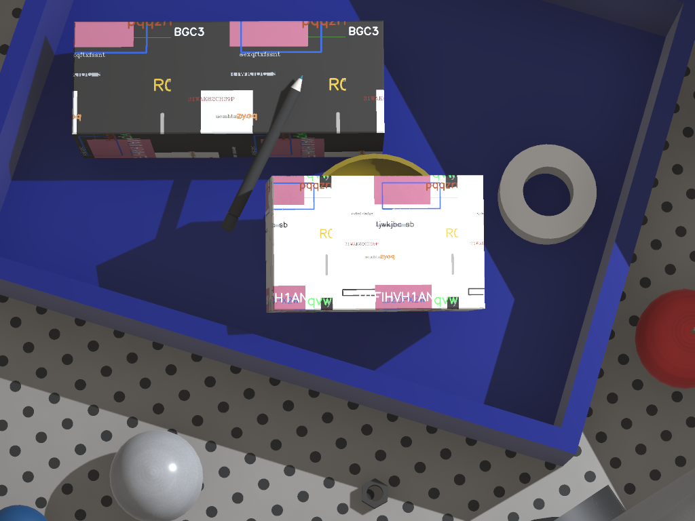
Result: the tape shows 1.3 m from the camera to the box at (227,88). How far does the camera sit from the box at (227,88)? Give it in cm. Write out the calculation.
Distance: about 130.0 cm (as stated)
So the depth is 130.0 cm.
